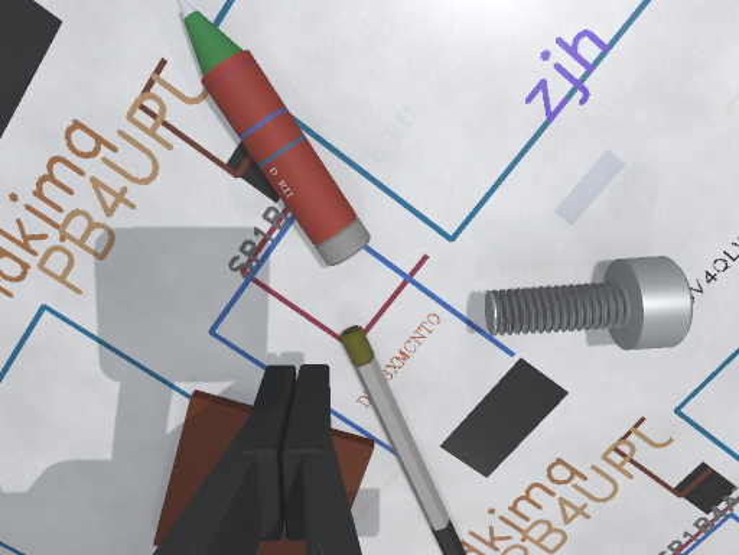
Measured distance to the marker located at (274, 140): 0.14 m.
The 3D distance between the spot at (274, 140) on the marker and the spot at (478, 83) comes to 0.059 m.
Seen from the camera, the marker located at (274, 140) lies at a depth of 0.14 m.
